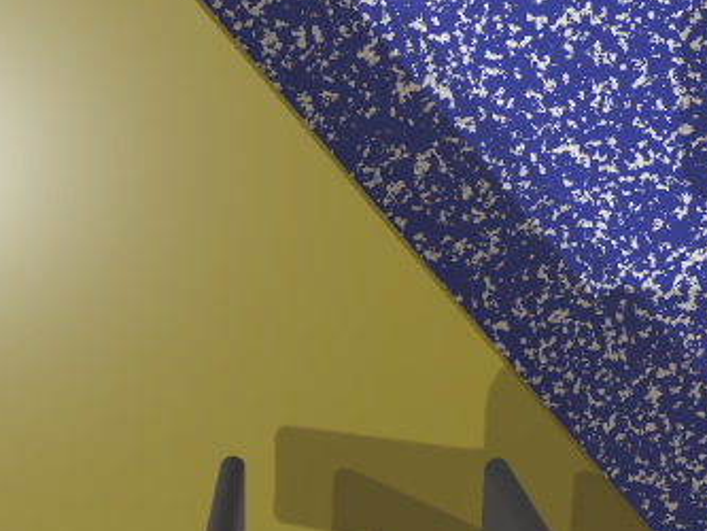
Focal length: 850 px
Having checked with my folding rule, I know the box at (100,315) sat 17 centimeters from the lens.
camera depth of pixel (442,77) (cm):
26
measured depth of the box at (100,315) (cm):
17
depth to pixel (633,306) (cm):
27
